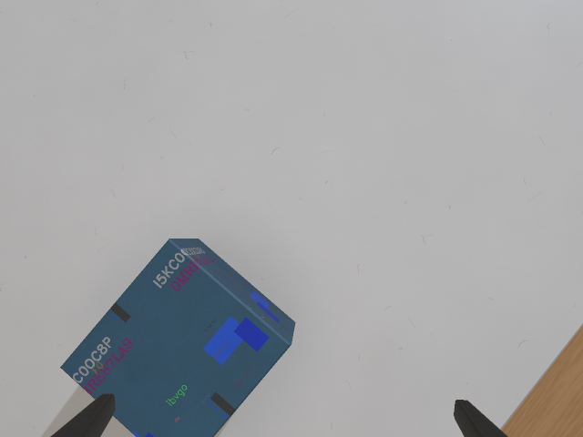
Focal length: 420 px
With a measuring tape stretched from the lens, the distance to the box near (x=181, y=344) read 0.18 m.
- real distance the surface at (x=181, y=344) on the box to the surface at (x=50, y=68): 0.175 m
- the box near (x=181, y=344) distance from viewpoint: 0.18 m
